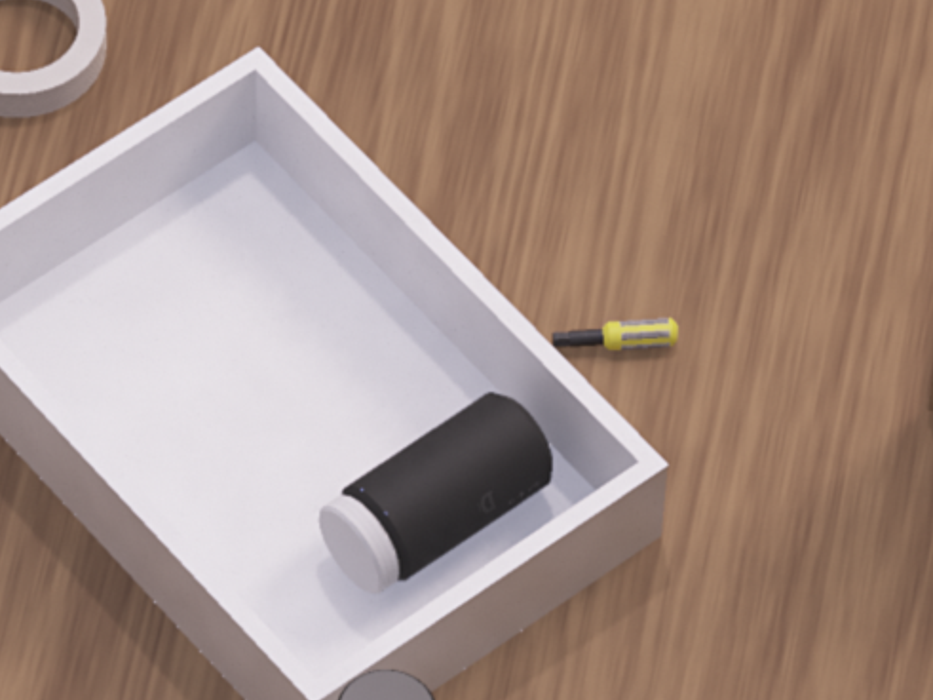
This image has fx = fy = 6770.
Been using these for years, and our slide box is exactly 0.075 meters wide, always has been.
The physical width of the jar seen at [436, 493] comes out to 0.06 meters.
